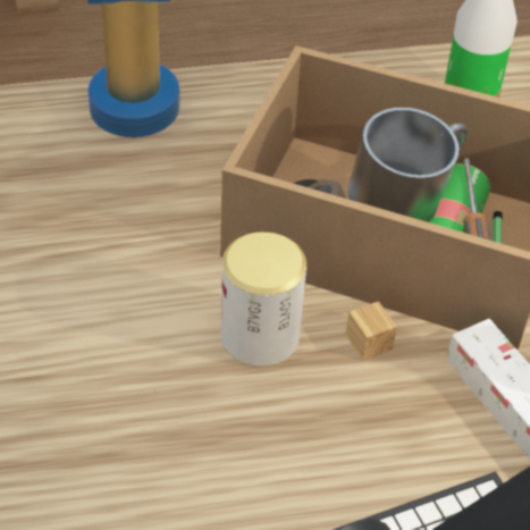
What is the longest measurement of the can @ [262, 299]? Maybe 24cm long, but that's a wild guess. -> About 12cm.
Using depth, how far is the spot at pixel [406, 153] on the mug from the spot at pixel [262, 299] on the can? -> ~26cm
